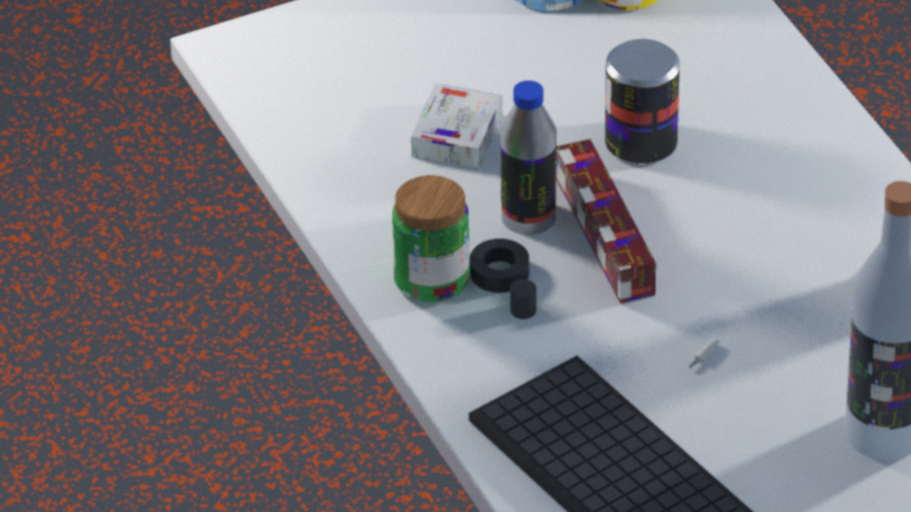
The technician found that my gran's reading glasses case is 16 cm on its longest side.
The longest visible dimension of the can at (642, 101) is 13 cm.
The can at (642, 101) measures 7 cm across.
